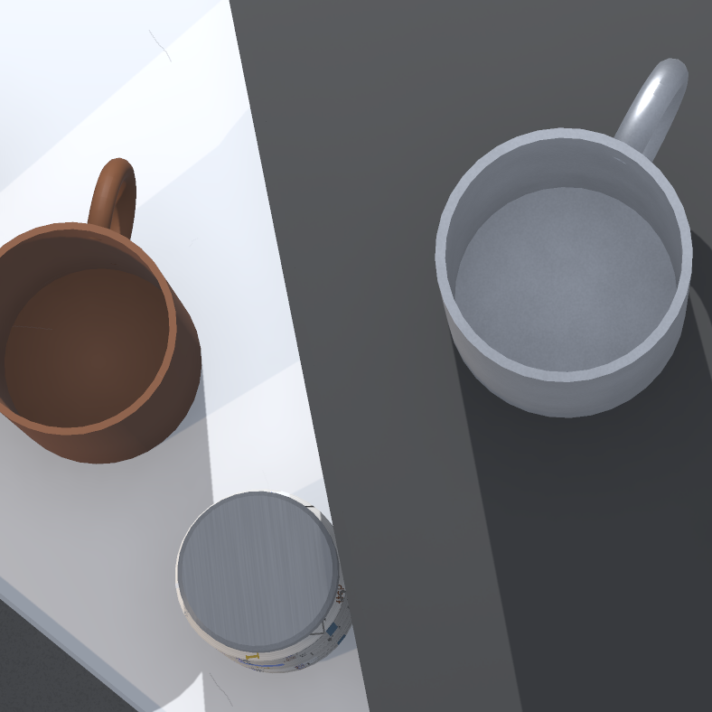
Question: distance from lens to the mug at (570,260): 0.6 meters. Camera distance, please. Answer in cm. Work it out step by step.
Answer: Distance = 60.0 cm, as given
Answer: 60.0 cm
